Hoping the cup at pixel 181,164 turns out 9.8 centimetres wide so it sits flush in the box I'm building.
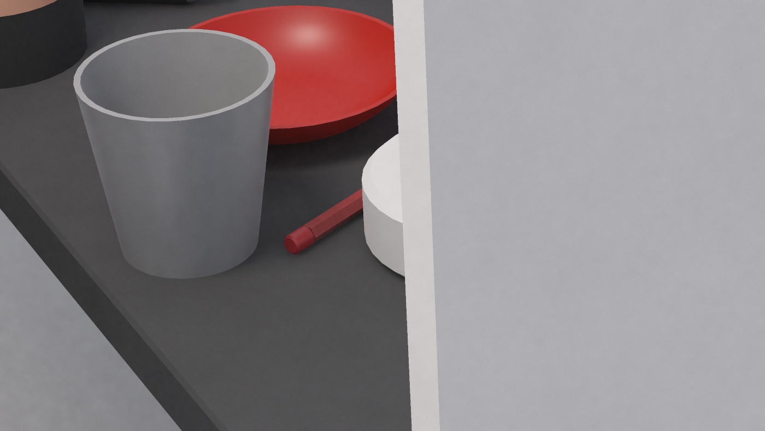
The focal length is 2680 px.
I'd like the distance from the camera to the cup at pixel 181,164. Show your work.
True size ≈ 7.8 cm
Opposite edges: (100, 176), (269, 127)
Size in the image = √((269 - 100)² + (176 - 127)²) = 176 px
Distance from the camera = focal length · true size / size in the image = 2680 · 7.8 / 176 = 118.8 cm
